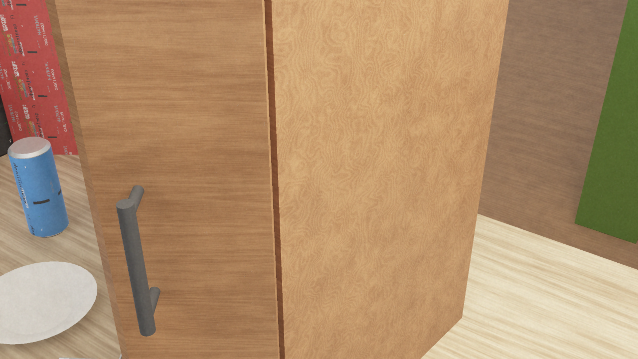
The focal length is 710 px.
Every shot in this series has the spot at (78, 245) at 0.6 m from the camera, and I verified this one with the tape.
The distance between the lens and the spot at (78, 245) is 0.6 m.
